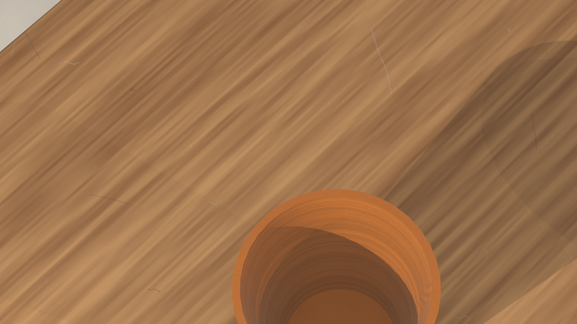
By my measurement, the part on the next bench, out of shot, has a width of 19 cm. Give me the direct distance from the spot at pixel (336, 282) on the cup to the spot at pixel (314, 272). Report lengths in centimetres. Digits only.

1.6

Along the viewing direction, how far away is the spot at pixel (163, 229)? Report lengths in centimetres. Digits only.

63

